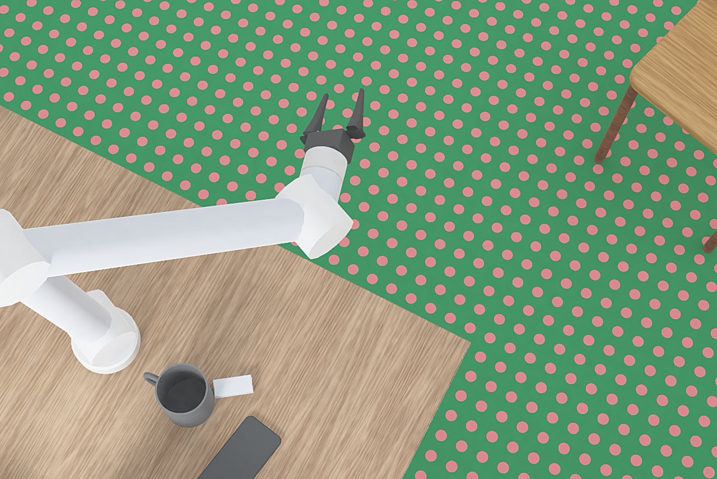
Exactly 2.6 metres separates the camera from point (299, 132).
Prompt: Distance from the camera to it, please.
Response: 2.6 metres

